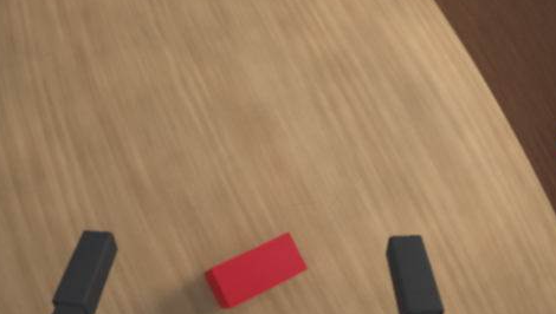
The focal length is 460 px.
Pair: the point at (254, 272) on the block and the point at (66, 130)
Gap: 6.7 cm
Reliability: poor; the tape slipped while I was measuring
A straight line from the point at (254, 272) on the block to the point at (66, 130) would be 10.5 cm long.
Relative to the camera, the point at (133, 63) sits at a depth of 21.3 cm.
